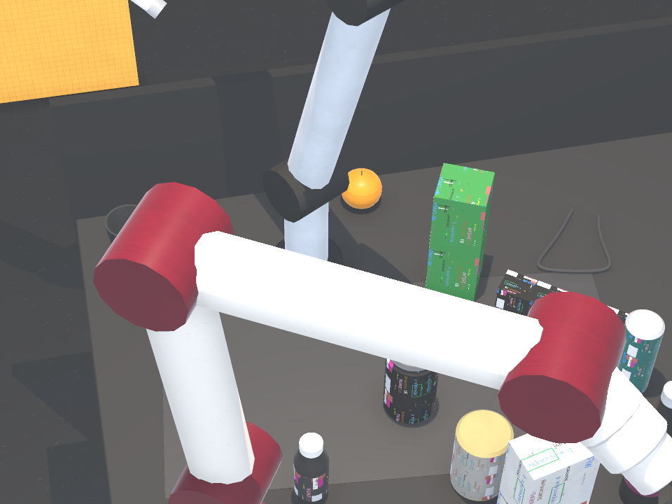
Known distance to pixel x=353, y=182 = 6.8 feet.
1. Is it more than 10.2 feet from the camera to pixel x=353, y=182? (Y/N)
N
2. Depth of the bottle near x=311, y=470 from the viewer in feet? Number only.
5.5
